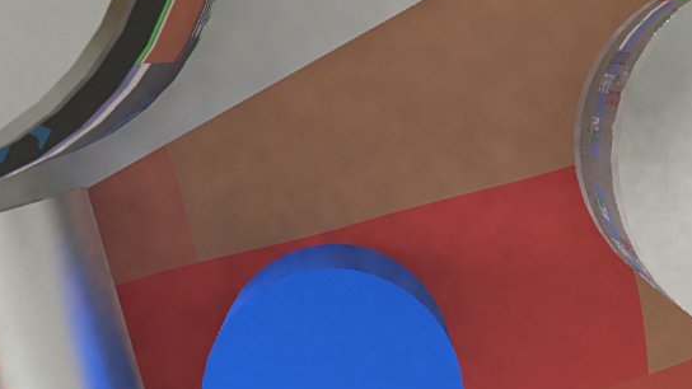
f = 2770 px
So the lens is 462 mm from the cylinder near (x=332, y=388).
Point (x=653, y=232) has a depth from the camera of 427 mm.
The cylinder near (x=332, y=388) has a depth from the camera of 462 mm.
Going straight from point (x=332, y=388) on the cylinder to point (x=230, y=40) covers 84 mm.
